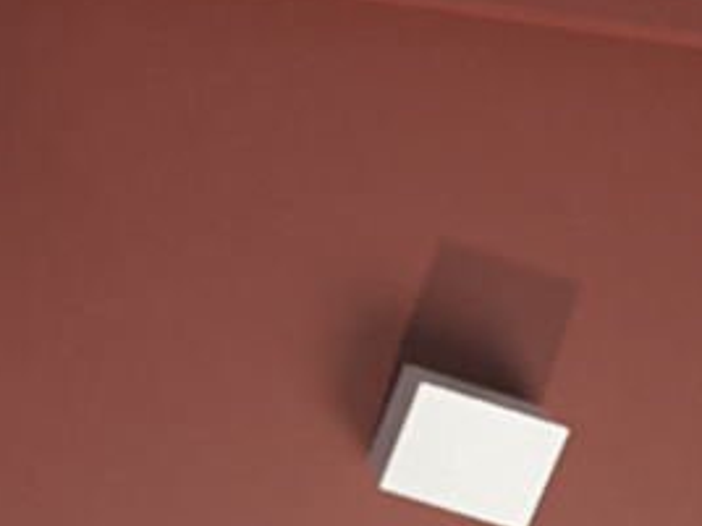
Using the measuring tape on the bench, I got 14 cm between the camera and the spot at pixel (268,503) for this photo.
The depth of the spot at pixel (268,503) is 14 cm.
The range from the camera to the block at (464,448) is 13 cm.
